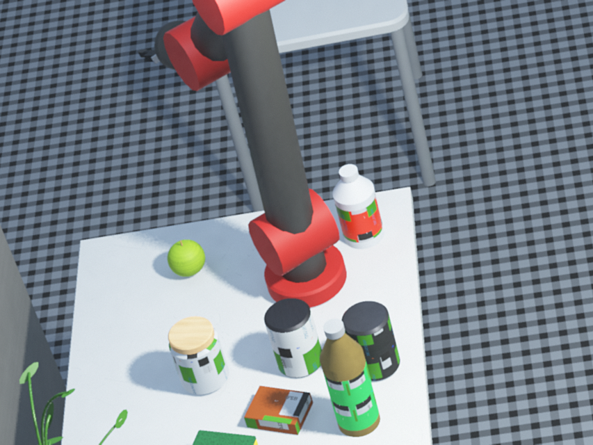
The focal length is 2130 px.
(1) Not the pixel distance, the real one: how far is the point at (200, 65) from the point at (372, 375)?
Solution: I'd say 1.8 ft.
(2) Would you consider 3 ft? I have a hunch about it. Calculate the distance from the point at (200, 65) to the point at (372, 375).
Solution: About 1.8 ft apart.
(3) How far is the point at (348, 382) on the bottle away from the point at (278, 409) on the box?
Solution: My estimate is 0.6 ft.
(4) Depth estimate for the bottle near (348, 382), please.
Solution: About 10.3 ft.
